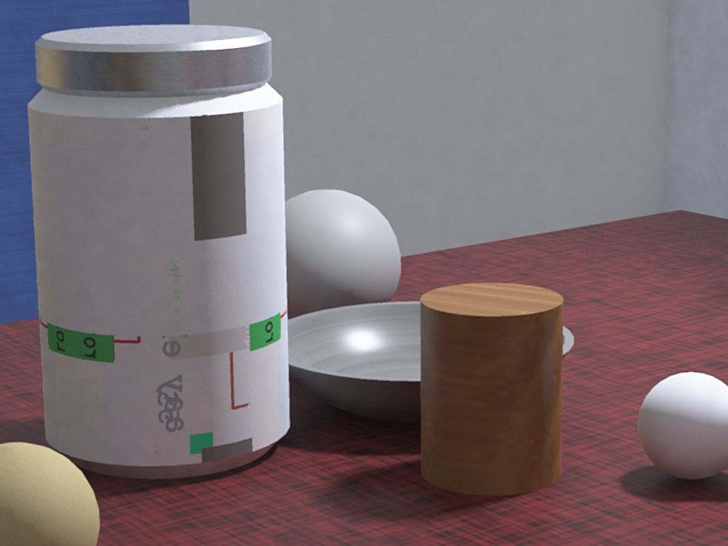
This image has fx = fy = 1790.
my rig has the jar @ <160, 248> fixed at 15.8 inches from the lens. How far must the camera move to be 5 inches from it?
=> That would be 10.8 inches.
